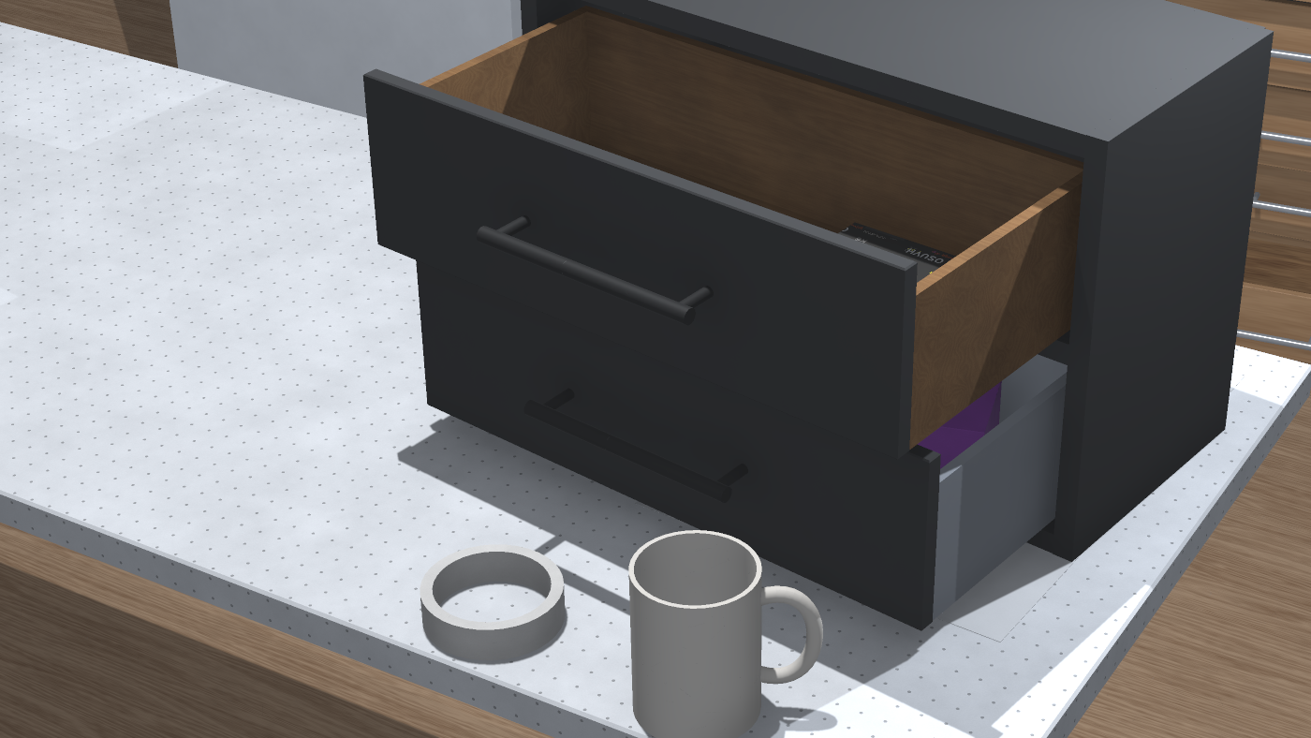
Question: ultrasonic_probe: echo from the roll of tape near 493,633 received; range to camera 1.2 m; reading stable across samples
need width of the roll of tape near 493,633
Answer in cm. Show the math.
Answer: Depth = 120.0 cm (from the question)
Edge pixels: (422, 608), (564, 596)
Size in the image = sqrt((564 - 422)^2 + (608 - 596)^2) = 143 px
Focal length: about 2430 px
Real size = depth * size in the image / focal length = 120.0 * 143 / 2430 = 7.1 cm
